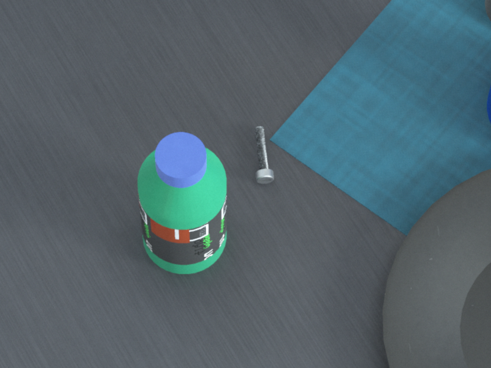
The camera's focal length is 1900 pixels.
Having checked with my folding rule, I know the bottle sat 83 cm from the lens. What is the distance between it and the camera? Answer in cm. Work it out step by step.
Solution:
Depth ≈ 83.0 cm (your figure)
So the depth is 83.0 cm.
